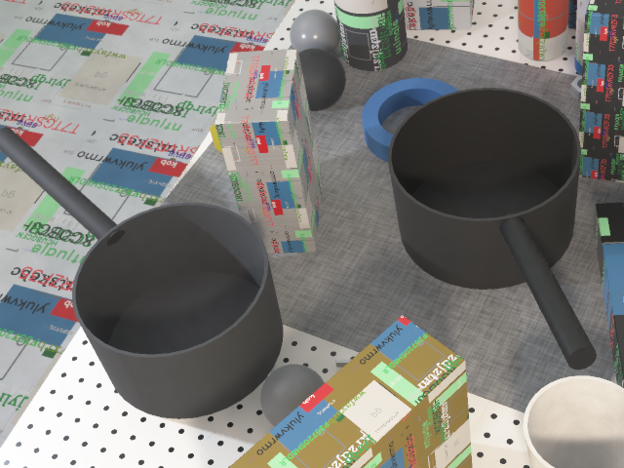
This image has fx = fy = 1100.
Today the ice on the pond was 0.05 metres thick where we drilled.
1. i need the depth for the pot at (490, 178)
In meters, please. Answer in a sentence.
In camera coordinates, the pot at (490, 178) has a depth of 1.083 metres.
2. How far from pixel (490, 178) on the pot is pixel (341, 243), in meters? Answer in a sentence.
Between pixel (490, 178) on the pot and pixel (341, 243), the distance is 0.162 metres.
